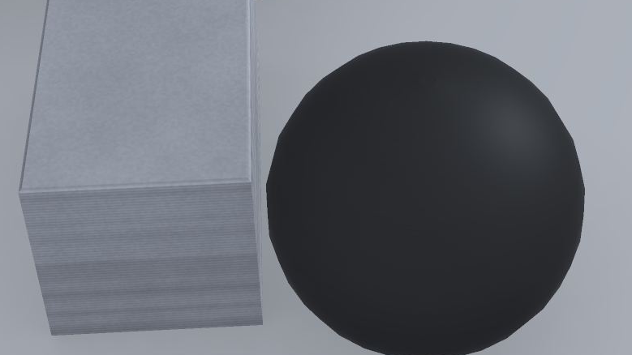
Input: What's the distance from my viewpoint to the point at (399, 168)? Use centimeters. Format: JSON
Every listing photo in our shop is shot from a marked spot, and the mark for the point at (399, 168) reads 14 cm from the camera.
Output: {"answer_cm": 14}
